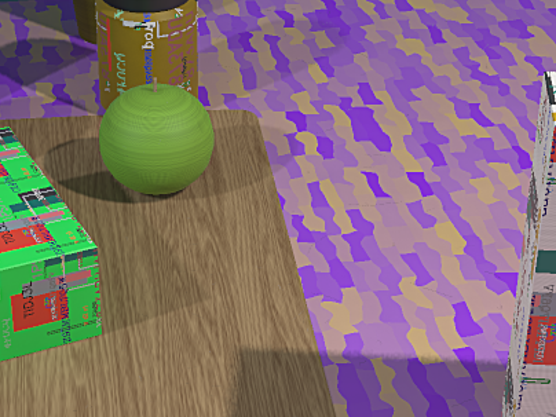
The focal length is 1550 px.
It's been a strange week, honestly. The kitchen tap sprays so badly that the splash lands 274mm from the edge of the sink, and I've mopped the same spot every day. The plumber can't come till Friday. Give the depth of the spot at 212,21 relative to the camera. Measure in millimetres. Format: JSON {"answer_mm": 1375}
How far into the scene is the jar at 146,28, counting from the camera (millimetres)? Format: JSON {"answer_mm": 1158}
